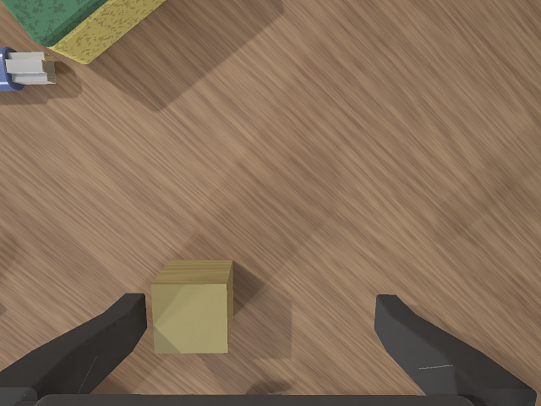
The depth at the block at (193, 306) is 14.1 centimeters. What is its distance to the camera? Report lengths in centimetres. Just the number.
14.1

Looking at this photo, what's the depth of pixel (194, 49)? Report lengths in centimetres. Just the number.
15.3

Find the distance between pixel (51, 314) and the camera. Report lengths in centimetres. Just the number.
17.2

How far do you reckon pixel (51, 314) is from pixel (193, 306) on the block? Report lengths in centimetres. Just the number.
8.6

